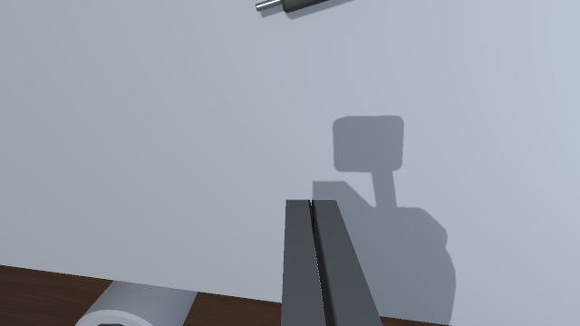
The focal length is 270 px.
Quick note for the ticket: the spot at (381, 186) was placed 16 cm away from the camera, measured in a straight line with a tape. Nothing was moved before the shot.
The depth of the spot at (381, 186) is 16 cm.
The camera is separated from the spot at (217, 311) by 103 cm.
